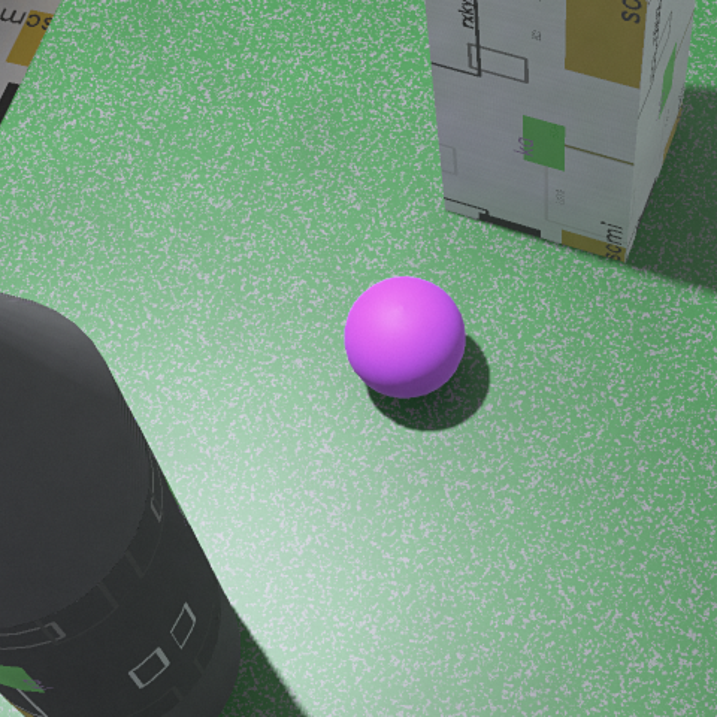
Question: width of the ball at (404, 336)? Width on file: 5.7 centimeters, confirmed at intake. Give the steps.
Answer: Physical span: about 5.7 cm (given)
Answer: 5.7 cm
